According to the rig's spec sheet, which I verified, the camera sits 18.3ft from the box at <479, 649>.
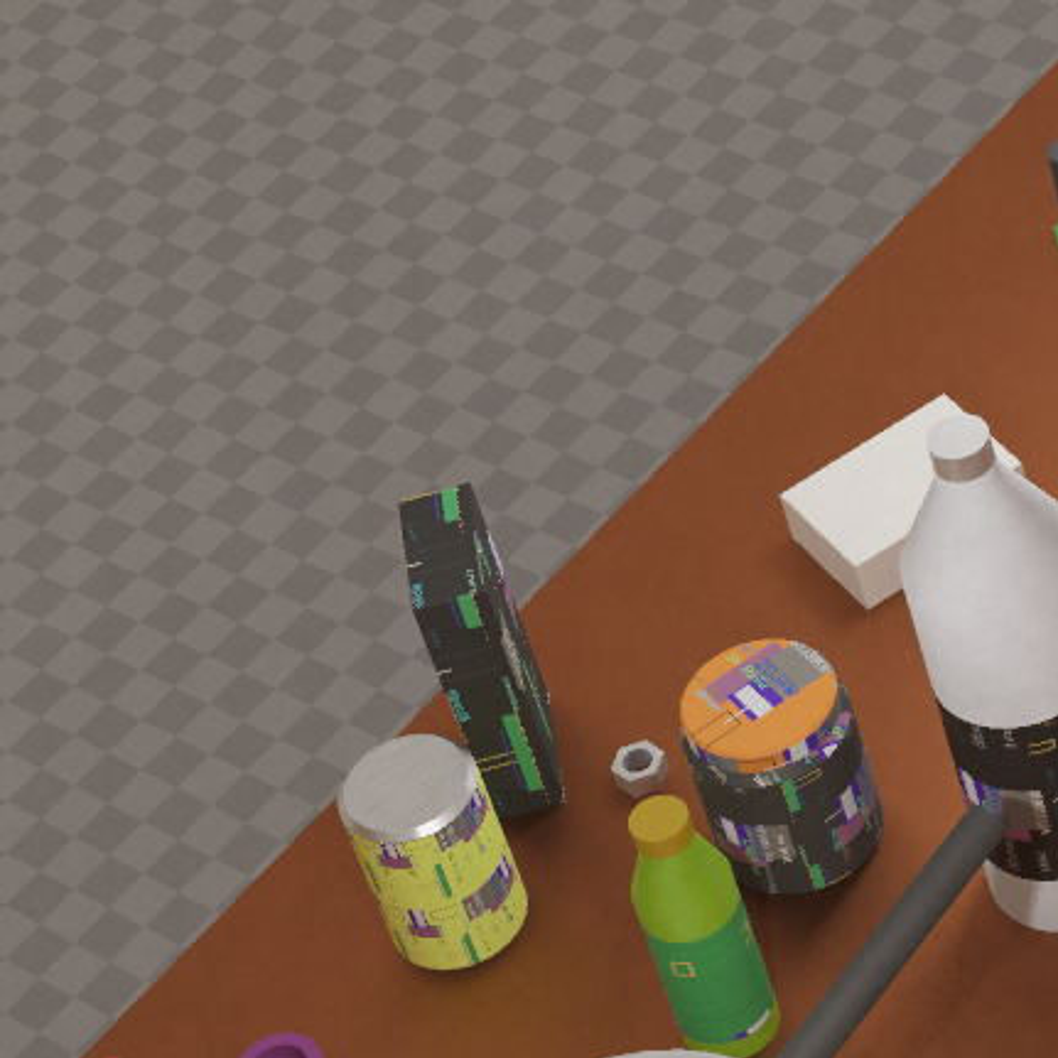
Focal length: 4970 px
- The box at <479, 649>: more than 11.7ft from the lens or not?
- yep
